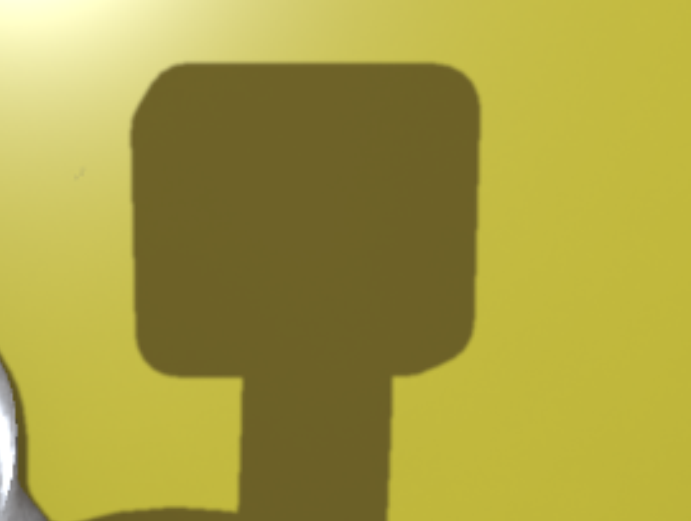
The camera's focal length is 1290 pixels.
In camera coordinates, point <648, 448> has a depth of 7.3 in.
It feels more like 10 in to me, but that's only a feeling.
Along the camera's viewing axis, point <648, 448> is 7.3 in out.
